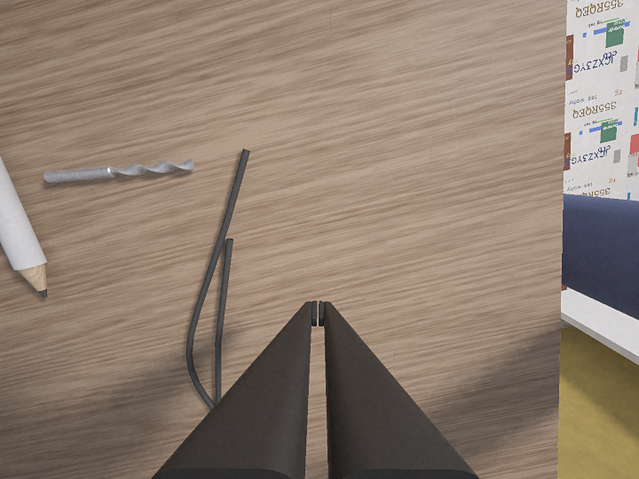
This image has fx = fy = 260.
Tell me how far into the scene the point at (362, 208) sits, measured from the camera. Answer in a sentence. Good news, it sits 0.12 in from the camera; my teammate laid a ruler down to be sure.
Roughly 6.2 in. The 0.12 in figure must have the wrong number or unit.
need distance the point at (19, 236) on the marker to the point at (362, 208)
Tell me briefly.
Roughly 7.8 in in a straight line.
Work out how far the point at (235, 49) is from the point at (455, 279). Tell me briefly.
Somewhere around 7.4 in.
